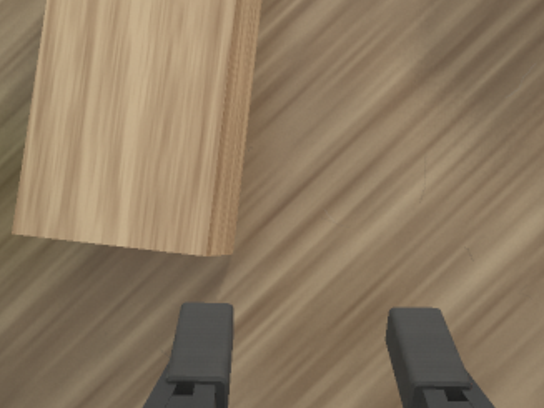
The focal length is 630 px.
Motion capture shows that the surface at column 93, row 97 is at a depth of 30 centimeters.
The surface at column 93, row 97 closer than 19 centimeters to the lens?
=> No
